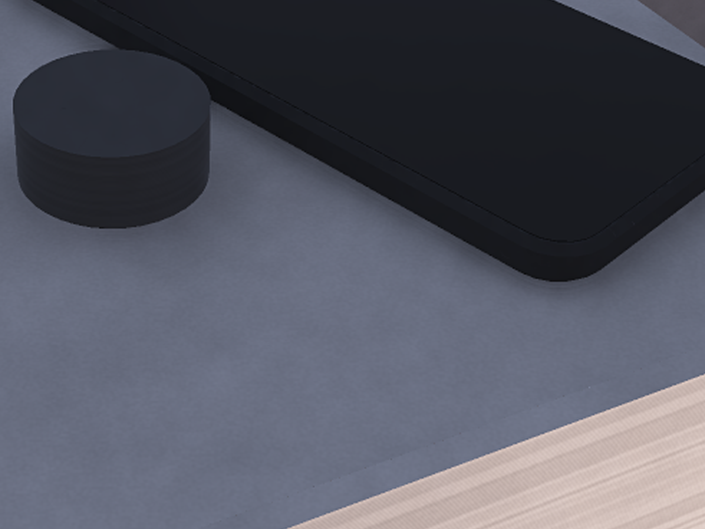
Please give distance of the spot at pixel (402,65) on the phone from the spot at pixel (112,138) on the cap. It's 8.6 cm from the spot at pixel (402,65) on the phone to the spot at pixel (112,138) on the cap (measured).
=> It comes to 8.6 cm.
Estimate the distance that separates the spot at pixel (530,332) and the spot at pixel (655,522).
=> It comes to 5.6 cm.
